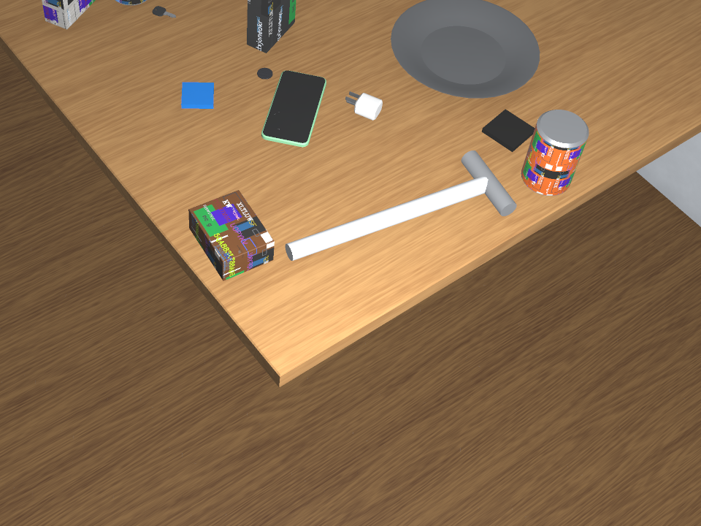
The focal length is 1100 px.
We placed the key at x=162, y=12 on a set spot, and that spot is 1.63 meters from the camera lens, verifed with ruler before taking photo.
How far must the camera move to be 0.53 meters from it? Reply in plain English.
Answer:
Going by the figure you gave, it's 1.1 meters.
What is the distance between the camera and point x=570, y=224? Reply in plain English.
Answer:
2.57 meters.
